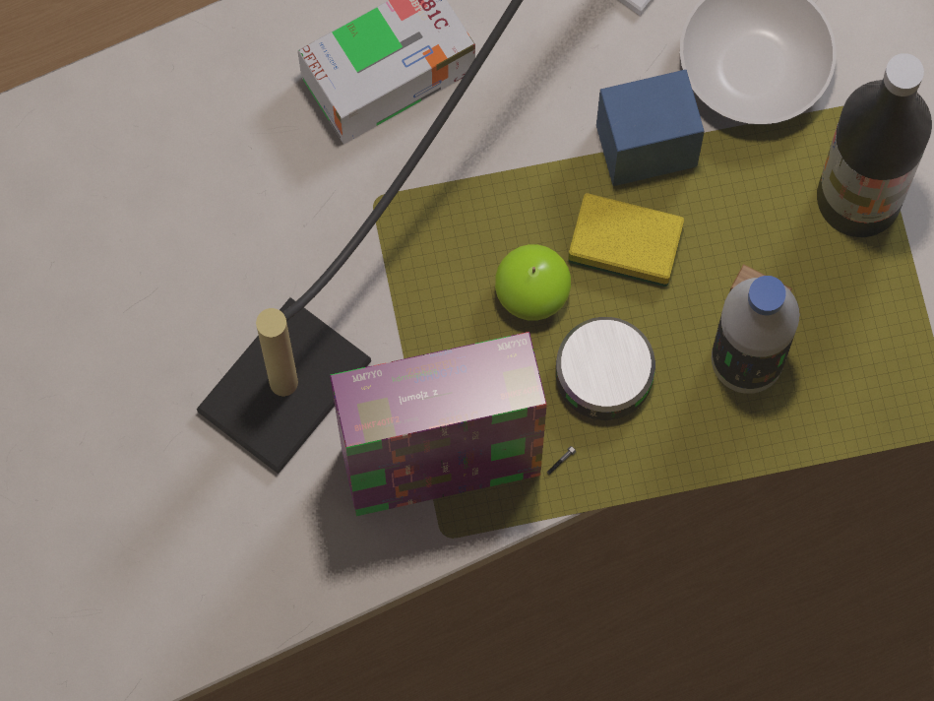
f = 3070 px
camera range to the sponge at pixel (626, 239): 2.67 metres.
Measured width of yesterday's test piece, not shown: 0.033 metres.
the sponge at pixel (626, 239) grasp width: 0.06 metres.
